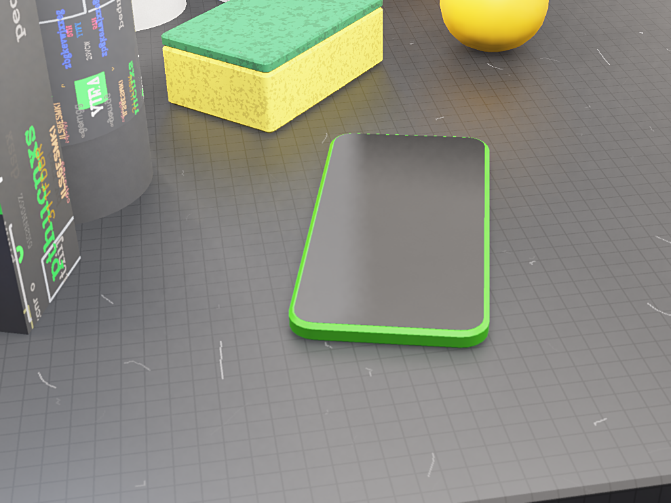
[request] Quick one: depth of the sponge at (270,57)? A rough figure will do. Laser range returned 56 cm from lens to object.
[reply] 56 cm
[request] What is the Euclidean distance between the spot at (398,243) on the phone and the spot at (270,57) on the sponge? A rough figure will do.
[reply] 14 cm
